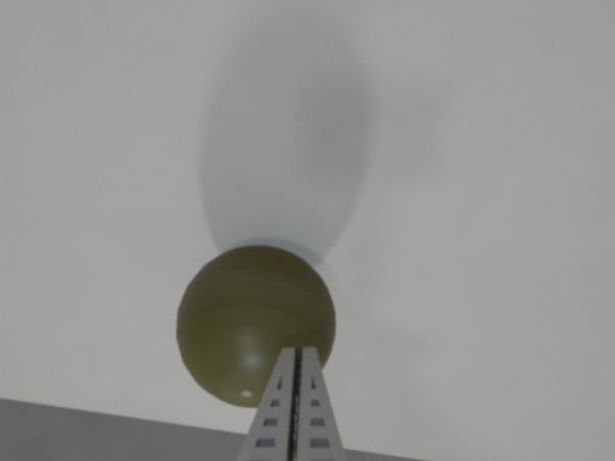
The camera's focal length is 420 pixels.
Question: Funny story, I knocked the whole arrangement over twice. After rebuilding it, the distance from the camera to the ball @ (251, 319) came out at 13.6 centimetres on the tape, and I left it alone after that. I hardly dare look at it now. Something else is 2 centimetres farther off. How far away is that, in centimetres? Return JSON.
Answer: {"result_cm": 15.6}

